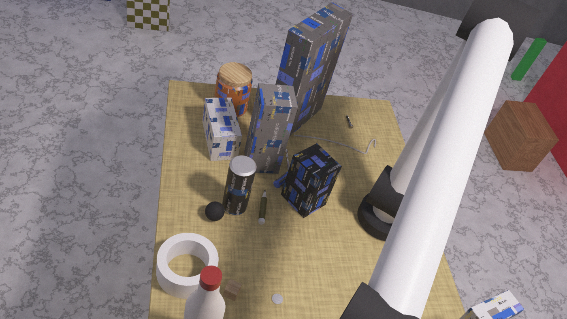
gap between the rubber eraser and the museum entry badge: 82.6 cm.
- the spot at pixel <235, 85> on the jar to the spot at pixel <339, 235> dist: 41.9 cm.
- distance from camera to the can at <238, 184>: 97.4 cm.
